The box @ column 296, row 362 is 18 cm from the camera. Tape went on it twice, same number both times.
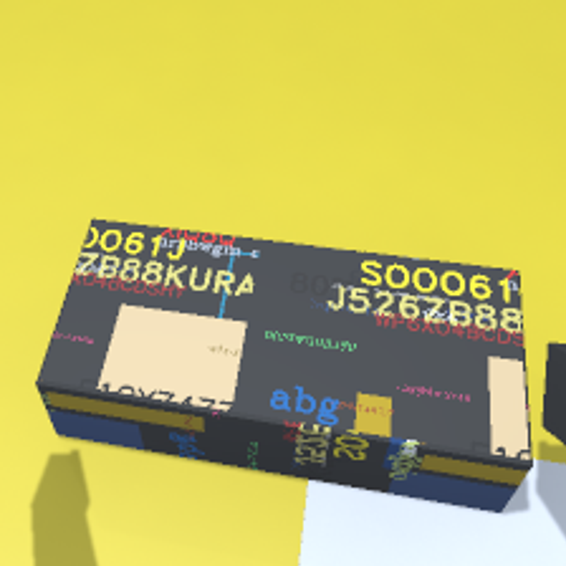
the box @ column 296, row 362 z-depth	18 cm
